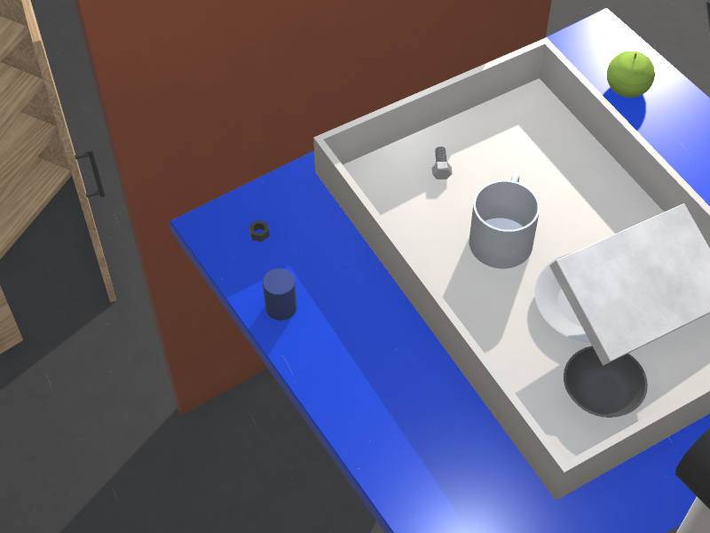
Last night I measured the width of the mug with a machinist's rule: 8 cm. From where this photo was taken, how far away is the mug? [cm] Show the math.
Actual size ~ 8.0 cm, as given
Edges: (472, 216), (536, 224)
Apparent size = sqrt((536 - 472)**2 + (224 - 216)**2) = 64 px
Focal length ~ 1210 px
Distance = focal length * actual size / apparent size = 1210 * 8.0 / 64 = 151.2 cm
